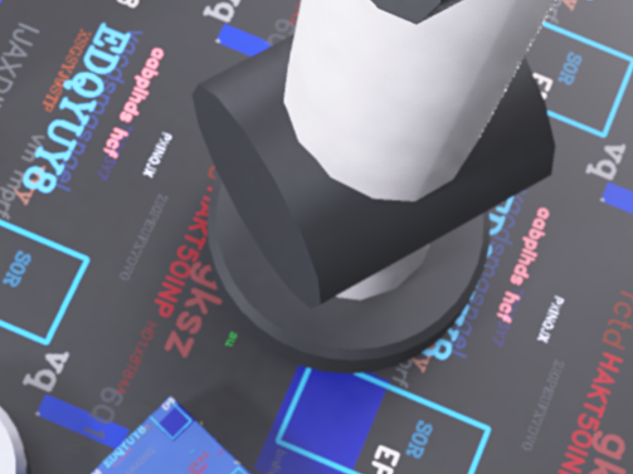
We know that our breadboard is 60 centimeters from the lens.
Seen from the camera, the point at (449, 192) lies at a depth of 65.6 centimeters.
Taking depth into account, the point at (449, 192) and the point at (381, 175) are 5.1 centimeters apart.
